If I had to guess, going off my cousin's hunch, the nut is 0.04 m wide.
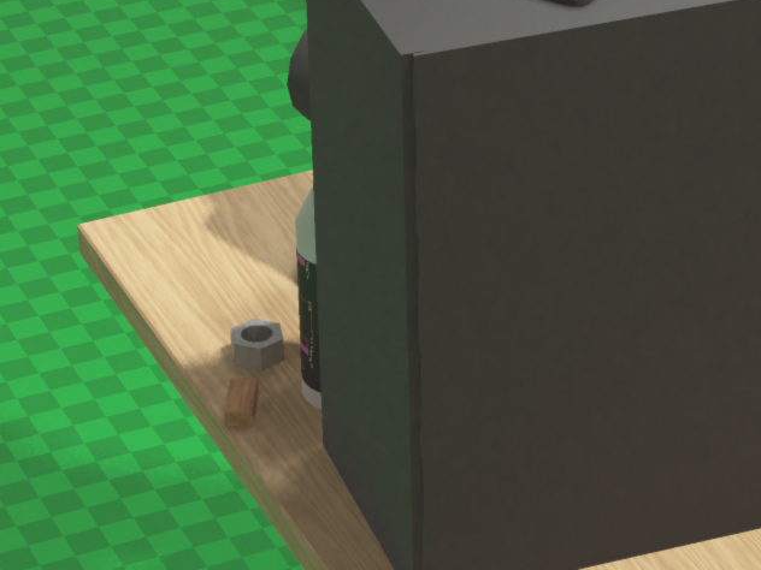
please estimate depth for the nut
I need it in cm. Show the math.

Real size ≈ 4.0 cm
Opposite edges: (231, 344), (283, 344)
Size in the image = 283 - 231 = 52 px
Focal length ≈ 3600 px
Distance = focal length · real size / size in the image = 3600 · 4.0 / 52 = 276.9 cm
